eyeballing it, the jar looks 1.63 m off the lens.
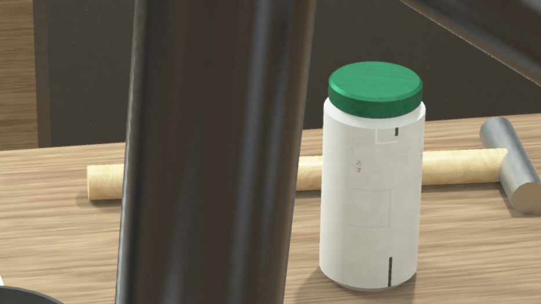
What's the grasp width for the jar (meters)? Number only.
0.07
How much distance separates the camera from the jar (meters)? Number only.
1.42
